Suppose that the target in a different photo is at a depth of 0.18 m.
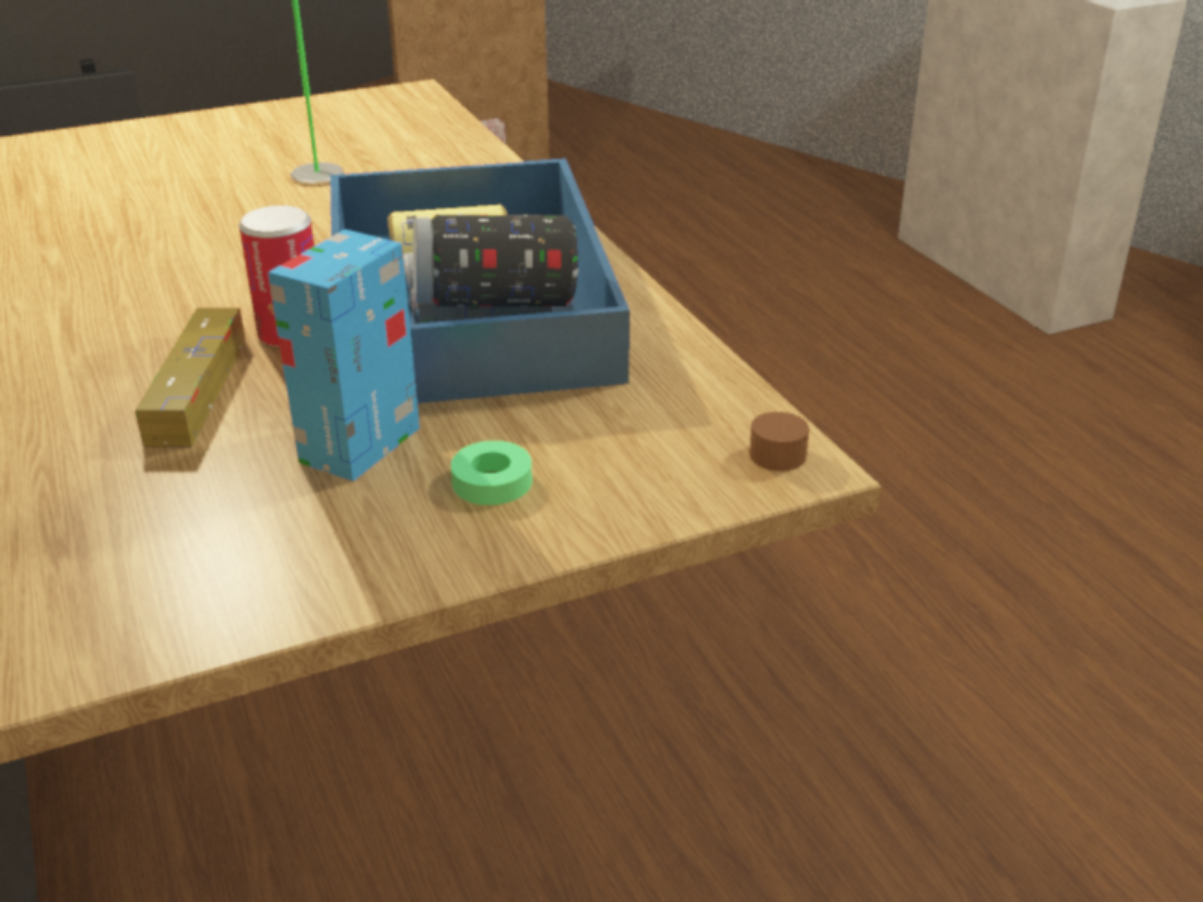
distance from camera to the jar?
about 1.15 m
